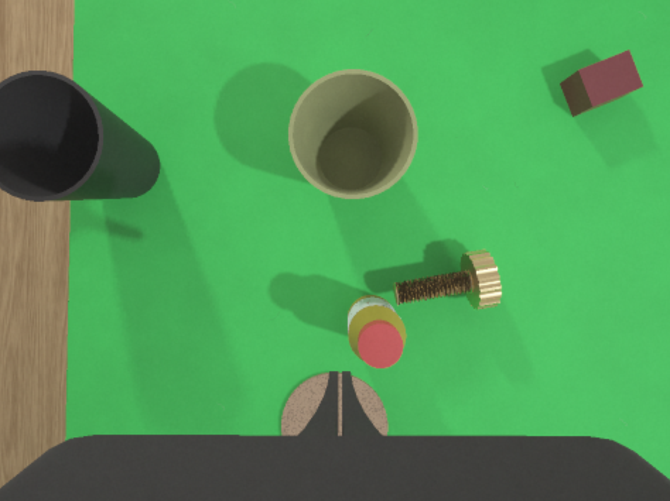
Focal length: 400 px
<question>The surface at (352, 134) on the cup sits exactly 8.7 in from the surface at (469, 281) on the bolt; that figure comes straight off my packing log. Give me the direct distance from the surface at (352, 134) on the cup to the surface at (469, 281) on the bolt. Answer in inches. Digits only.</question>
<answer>8.7</answer>
